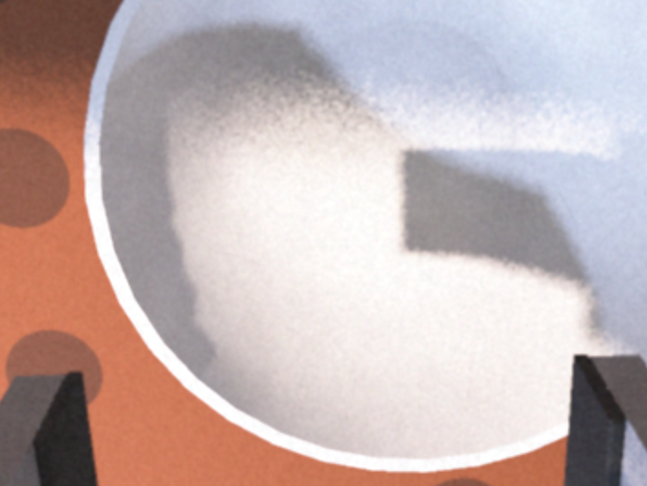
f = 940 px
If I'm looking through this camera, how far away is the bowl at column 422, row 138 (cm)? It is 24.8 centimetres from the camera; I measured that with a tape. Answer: 24.8 cm
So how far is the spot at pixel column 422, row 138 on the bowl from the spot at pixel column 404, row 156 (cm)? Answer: 0.7 cm
